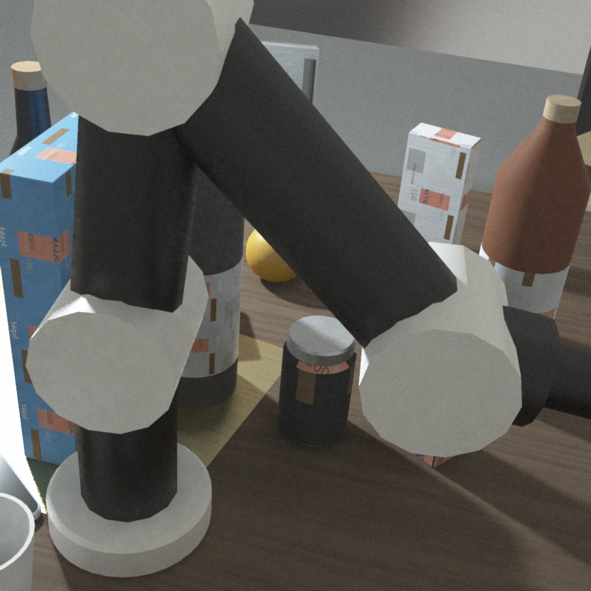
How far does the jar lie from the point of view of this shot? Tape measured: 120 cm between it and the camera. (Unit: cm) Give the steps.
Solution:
Distance ≈ 120.0 cm (as stated)
No estimate is needed, so the answer is 120.0 cm.
